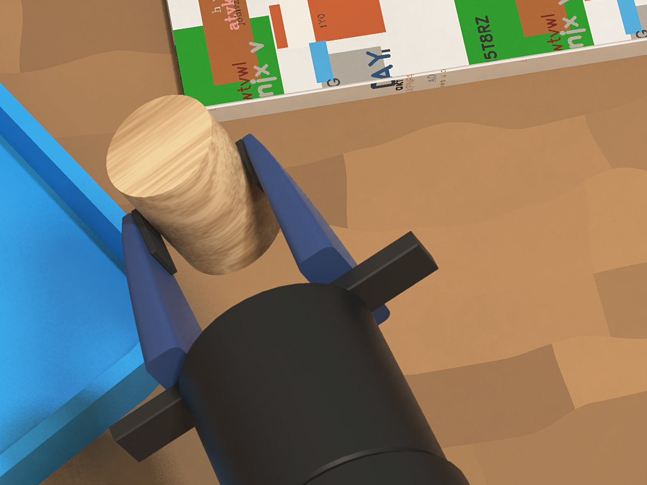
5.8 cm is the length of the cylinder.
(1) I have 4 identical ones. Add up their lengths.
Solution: 23.2 cm
